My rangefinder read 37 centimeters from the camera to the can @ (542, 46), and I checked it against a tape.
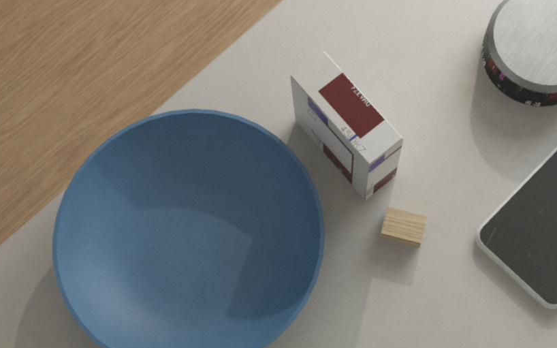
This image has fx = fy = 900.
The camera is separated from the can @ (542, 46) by 37 centimeters.
